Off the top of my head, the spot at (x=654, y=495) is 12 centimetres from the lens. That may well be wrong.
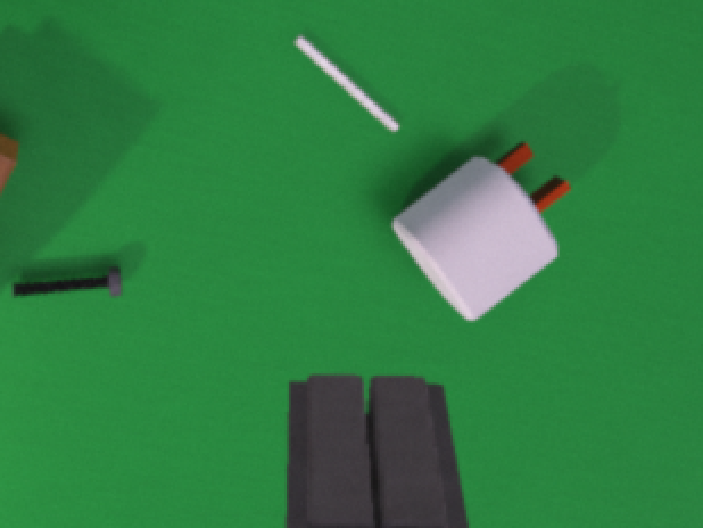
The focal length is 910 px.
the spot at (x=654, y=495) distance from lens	46 centimetres.
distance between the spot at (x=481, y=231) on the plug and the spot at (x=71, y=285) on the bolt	15 centimetres.
